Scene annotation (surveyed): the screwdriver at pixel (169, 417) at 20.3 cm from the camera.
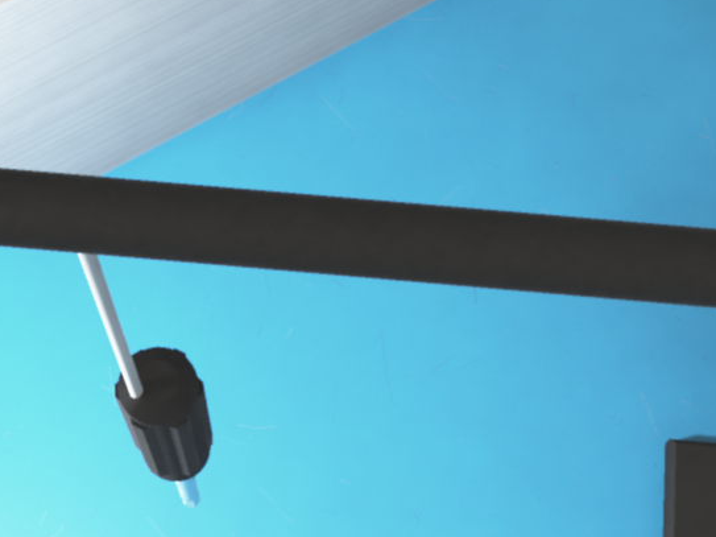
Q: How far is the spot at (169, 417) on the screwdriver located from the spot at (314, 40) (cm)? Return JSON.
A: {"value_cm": 31.2}
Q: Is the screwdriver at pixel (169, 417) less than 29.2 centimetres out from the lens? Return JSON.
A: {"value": true}
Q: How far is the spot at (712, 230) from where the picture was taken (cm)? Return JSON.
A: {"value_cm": 14}
